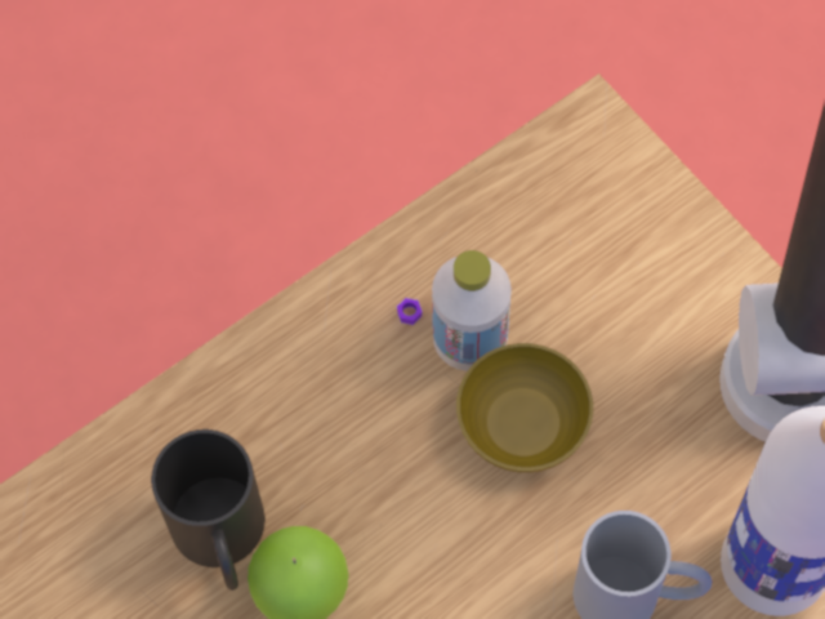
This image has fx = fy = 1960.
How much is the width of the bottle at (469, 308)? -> Around 0.06 m.
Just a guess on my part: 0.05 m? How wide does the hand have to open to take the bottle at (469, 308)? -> Around 0.06 m.
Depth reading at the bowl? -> Around 1.64 m.
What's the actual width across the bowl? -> Around 0.11 m.
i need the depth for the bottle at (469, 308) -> Around 1.56 m.
